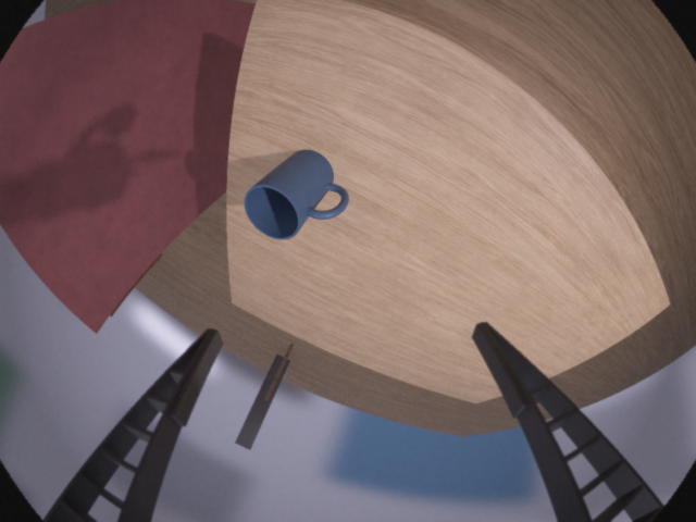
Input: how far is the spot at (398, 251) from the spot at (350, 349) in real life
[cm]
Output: Approximately 40.8cm.
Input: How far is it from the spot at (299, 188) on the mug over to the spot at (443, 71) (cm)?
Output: Approximately 20.3cm.
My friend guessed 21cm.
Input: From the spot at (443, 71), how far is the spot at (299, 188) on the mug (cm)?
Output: Approximately 20.3cm.
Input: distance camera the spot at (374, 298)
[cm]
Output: Approximately 48.6cm.
